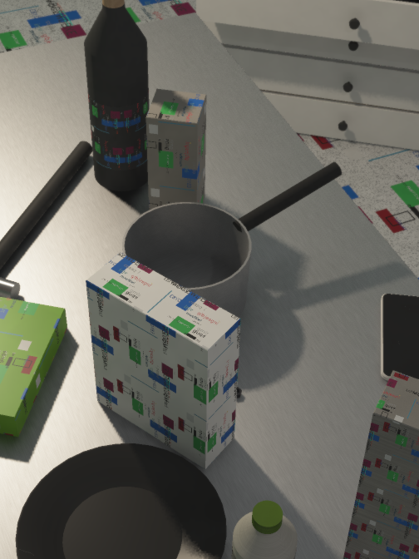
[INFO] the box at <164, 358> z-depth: 112 cm
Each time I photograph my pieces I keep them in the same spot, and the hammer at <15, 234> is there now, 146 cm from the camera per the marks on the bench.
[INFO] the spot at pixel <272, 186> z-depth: 158 cm
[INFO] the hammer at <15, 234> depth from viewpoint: 146 cm
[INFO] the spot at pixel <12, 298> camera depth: 139 cm
